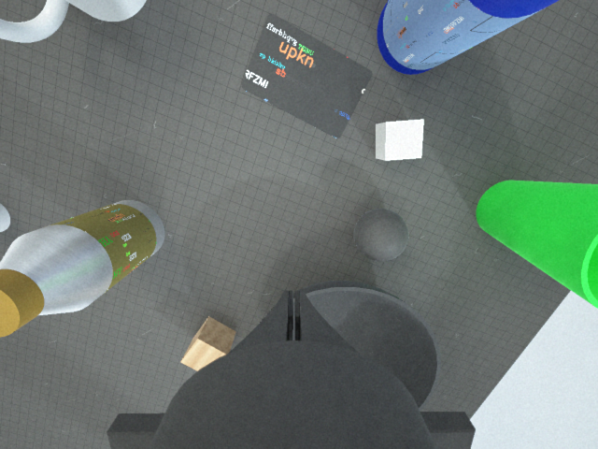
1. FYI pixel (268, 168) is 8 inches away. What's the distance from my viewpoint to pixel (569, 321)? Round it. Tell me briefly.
The depth is 15 inches.
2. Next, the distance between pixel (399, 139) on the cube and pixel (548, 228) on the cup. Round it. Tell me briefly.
It comes to 4 inches.
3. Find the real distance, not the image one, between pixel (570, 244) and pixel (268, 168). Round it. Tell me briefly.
I get 7 inches.
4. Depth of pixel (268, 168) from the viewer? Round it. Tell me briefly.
The camera is 8 inches from pixel (268, 168).
